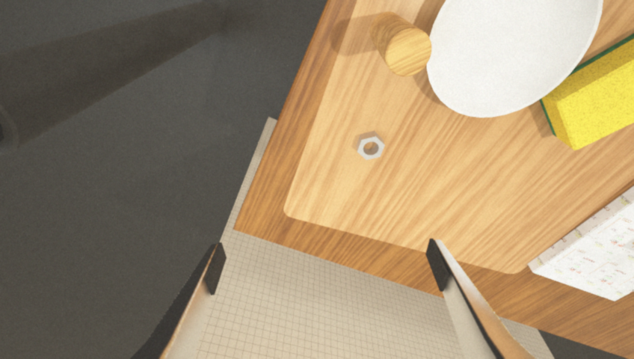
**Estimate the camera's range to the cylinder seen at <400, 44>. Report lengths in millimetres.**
182

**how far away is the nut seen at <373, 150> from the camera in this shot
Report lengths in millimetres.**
320

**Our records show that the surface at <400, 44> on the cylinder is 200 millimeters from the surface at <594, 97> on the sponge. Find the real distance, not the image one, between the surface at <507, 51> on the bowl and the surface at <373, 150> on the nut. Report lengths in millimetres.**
149

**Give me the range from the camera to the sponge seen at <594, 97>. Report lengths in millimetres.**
252

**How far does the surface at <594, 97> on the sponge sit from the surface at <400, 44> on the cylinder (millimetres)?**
200

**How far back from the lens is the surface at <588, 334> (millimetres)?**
550

